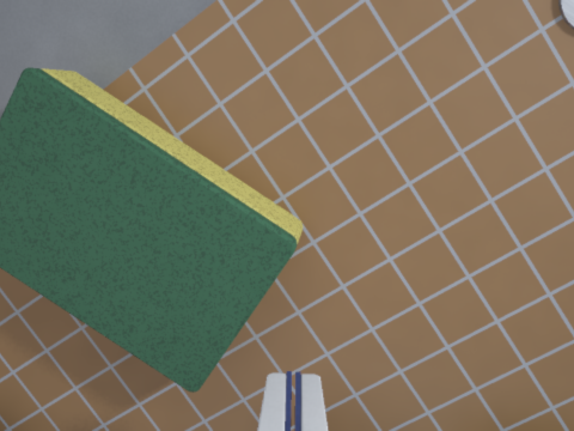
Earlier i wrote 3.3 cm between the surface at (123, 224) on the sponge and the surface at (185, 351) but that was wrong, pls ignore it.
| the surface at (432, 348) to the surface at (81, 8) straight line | 17.2 cm. |
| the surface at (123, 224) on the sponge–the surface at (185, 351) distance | 4.6 cm. |
